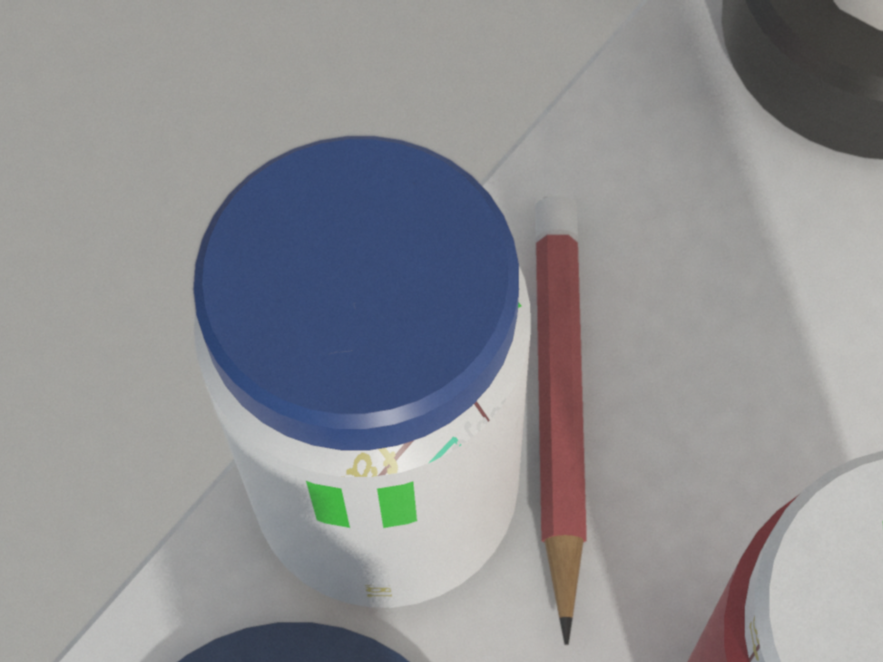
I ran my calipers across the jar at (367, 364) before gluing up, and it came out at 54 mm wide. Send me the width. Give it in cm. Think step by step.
Real size ≈ 5.4 cm (from the question)
So the width is 5.4 cm.
